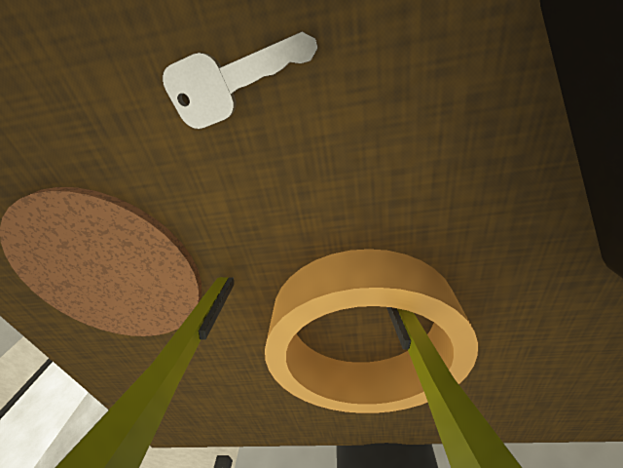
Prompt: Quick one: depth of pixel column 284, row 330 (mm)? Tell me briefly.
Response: The depth of pixel column 284, row 330 is 116 mm.

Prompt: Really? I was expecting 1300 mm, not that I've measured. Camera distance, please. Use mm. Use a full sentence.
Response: Seen from the camera, pixel column 284, row 330 lies at a depth of 116 mm.

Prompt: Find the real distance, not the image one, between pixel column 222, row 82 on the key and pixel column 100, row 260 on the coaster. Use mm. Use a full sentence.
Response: The 3D distance between pixel column 222, row 82 on the key and pixel column 100, row 260 on the coaster comes to 101 mm.

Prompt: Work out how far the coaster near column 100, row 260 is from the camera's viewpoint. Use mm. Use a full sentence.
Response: The range from the camera to the coaster near column 100, row 260 is 126 mm.

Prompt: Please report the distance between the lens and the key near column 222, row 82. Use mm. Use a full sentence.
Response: The key near column 222, row 82 sits 84 mm from the camera.

